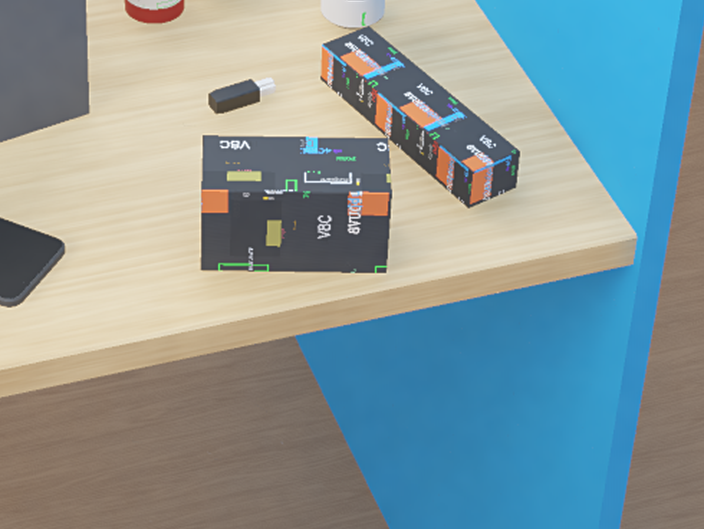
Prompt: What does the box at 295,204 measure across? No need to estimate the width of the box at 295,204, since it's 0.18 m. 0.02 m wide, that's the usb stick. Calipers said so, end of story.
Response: 0.18 m

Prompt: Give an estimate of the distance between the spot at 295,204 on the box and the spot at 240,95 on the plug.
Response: 0.28 m

